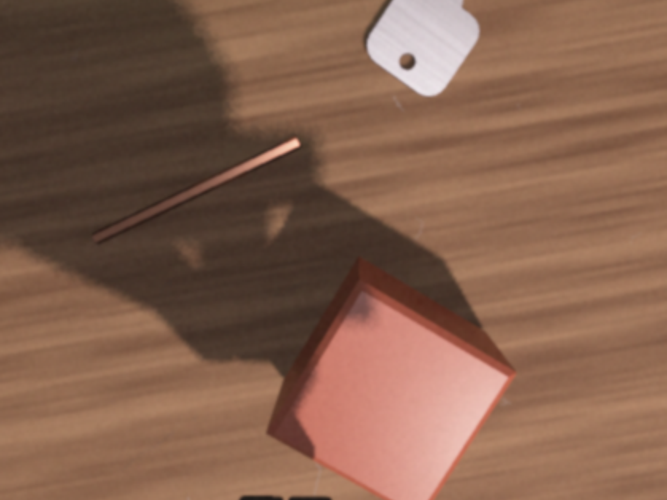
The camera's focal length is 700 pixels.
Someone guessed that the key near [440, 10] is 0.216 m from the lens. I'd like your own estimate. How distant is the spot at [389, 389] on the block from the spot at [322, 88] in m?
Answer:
~0.073 m
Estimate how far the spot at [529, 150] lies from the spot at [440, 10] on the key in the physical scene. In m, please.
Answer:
~0.039 m
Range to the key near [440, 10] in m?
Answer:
~0.16 m
